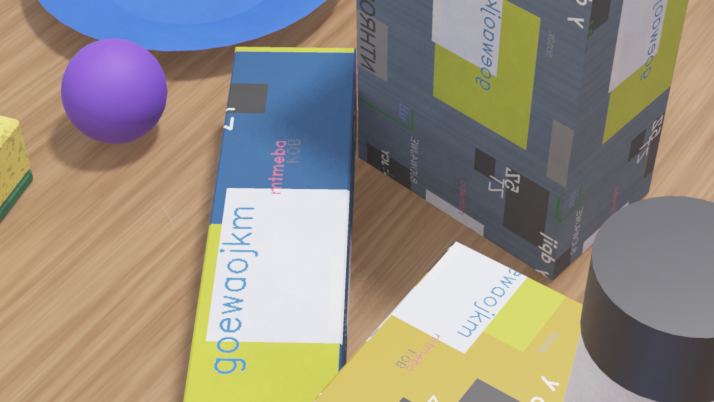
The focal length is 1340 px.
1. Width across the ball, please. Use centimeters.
4.3 centimeters
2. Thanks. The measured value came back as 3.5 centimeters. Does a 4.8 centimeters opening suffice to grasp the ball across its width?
yep
